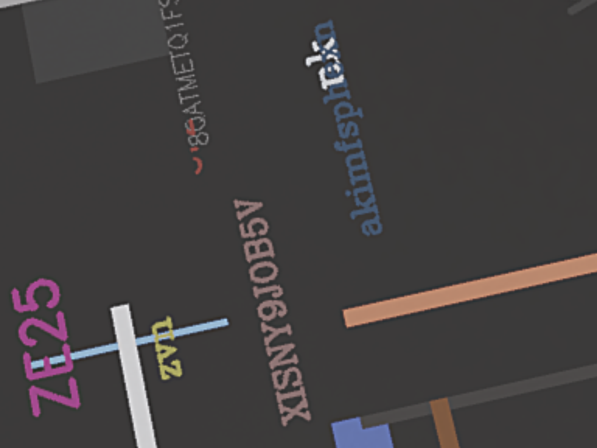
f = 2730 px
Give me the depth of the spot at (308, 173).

14.7 inches

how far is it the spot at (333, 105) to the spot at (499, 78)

0.9 inches

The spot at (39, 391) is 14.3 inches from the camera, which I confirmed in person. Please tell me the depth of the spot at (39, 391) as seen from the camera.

14.3 inches

